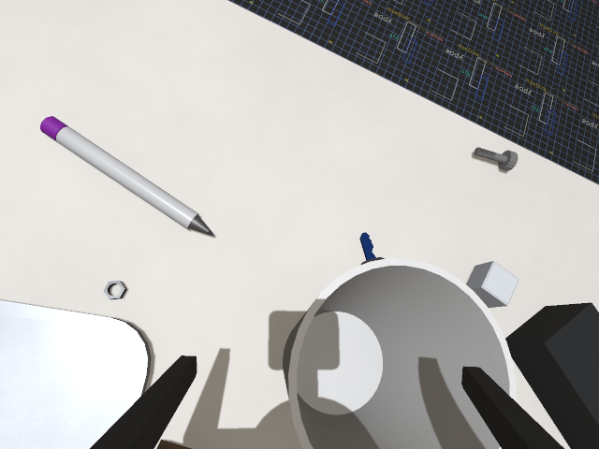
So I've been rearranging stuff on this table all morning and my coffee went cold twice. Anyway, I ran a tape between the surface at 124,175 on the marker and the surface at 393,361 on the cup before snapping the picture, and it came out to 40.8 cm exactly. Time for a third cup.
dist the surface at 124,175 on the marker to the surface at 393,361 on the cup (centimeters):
40.8
